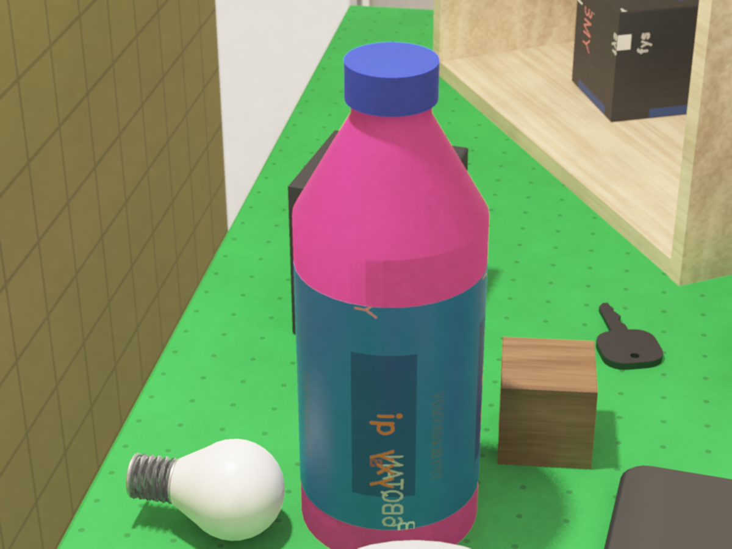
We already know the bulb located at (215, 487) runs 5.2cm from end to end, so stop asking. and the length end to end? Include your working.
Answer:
True size = 5.2 cm (from the question)
So the length is 5.2 cm.
